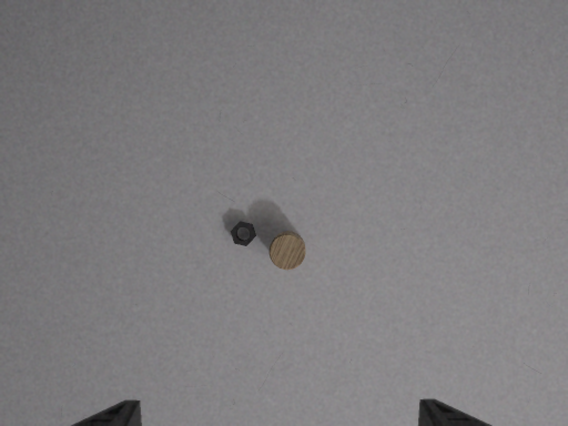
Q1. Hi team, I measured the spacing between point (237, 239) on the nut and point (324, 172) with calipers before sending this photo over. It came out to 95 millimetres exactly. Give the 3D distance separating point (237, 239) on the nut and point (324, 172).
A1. 95 millimetres

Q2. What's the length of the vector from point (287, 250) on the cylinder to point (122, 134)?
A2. 179 millimetres

